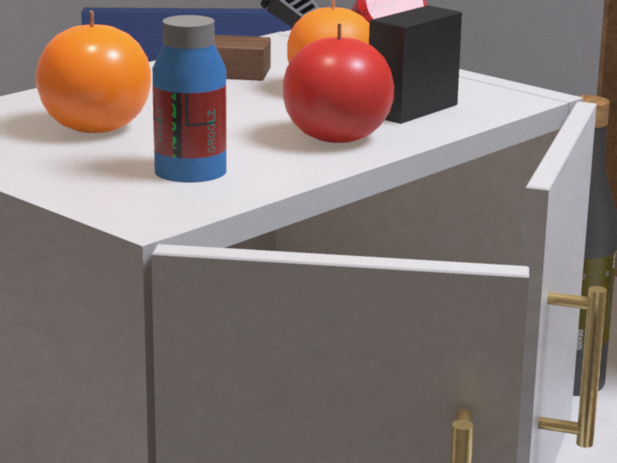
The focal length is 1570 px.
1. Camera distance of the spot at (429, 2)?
about 5.258 m
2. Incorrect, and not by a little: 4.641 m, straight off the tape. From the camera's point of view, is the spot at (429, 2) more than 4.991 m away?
nope
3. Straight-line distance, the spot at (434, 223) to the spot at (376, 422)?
about 0.35 m
